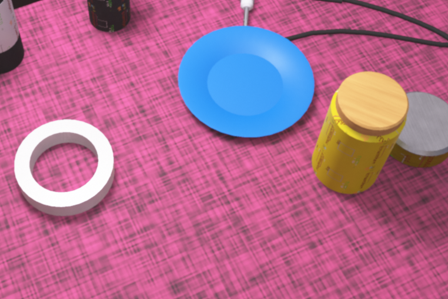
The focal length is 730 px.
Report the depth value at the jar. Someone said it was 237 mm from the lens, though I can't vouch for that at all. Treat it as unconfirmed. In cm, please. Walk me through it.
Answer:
Physical size ≈ 7.1 cm
Opposite edges: (326, 116), (391, 148)
Size in the image = √((391 - 326)² + (148 - 116)²) = 72 px
Distance = focal length × physical size / size in the image = 730 × 7.1 / 72 = 72.0 cm
